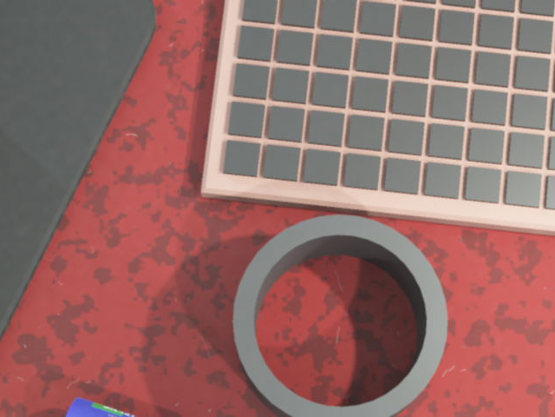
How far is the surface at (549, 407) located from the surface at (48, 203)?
25.3 centimetres
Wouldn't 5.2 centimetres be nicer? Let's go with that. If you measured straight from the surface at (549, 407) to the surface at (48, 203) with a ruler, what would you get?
25.3 centimetres
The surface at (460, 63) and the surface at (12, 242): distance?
22.8 centimetres
